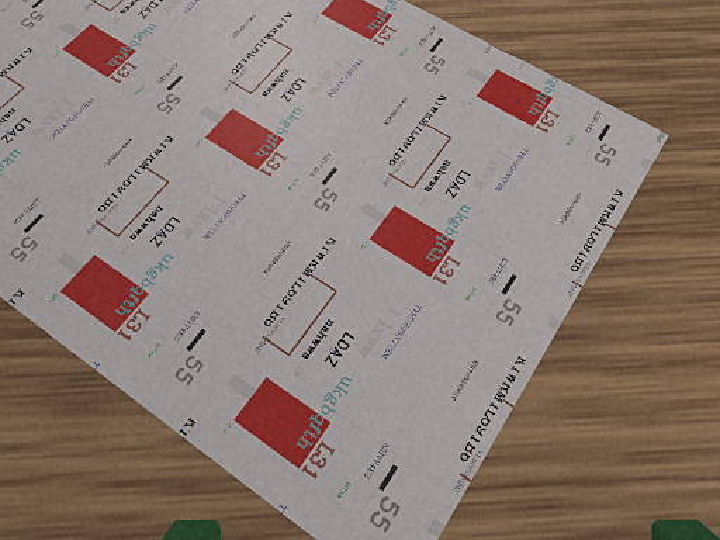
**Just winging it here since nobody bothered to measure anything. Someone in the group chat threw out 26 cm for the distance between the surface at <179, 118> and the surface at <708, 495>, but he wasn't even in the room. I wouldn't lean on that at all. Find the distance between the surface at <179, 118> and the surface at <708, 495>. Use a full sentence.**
From the surface at <179, 118> to the surface at <708, 495> it is 24 cm.

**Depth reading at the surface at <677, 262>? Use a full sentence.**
The depth of the surface at <677, 262> is 22 cm.

